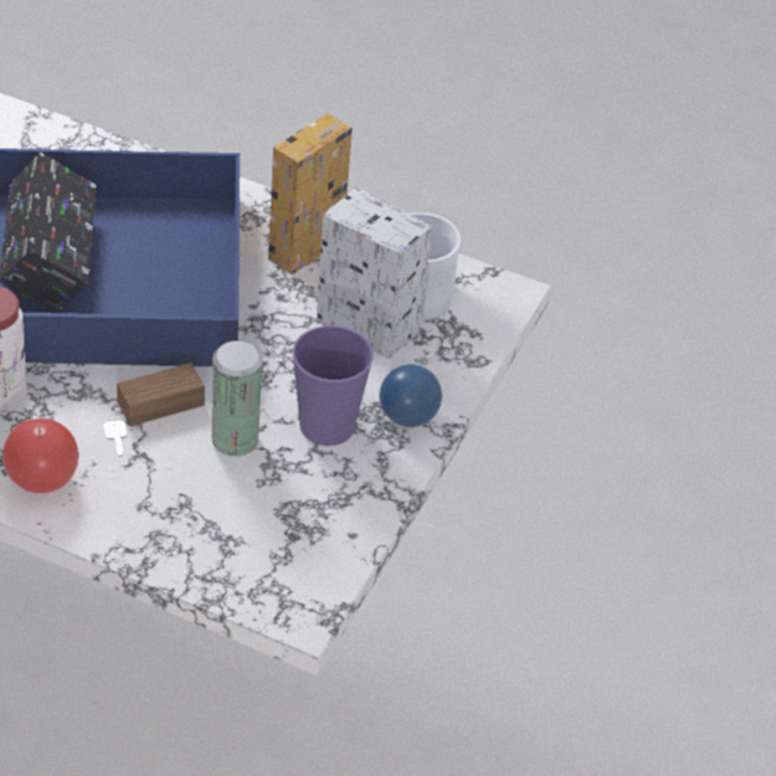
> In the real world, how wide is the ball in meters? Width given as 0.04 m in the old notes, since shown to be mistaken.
0.07
